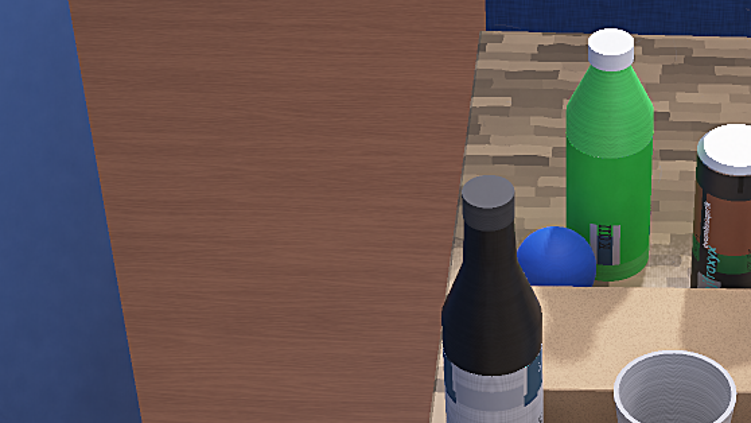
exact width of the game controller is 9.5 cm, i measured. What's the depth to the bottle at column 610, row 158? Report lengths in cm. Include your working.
Real size ≈ 5.7 cm
Opposite edges: (567, 154), (652, 154)
Size in pixels = 652 − 567 = 85 px
Focal length ≈ 2210 px
Distance = focal length × real size / size in pixels = 2210 × 5.7 / 85 = 148.2 cm
